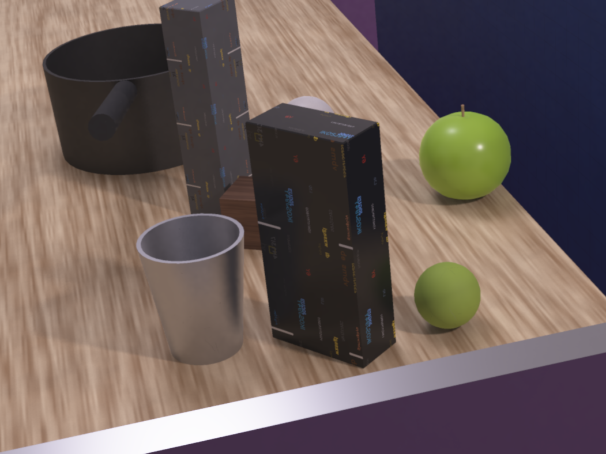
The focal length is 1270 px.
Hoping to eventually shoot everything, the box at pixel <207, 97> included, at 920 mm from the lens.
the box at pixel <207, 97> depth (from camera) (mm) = 1038
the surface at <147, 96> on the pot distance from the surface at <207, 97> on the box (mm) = 148
